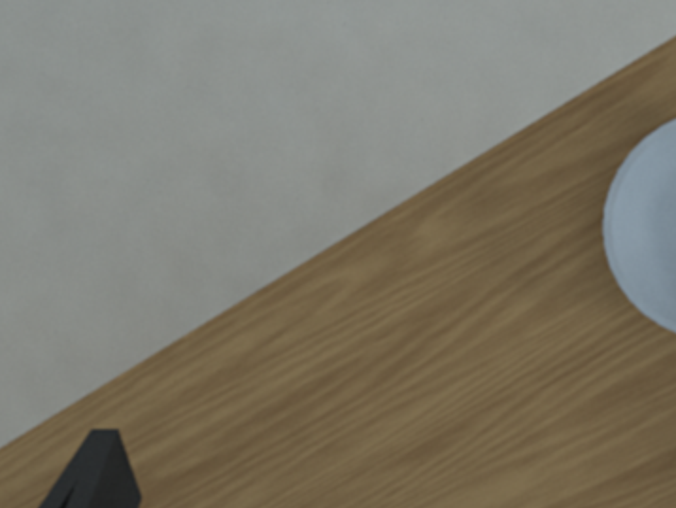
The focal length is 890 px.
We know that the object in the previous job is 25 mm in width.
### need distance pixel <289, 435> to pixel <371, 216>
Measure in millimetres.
898 mm

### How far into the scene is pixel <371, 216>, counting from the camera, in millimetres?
1257 mm

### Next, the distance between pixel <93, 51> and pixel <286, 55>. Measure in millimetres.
290 mm

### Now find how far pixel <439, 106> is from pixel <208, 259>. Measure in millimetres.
406 mm

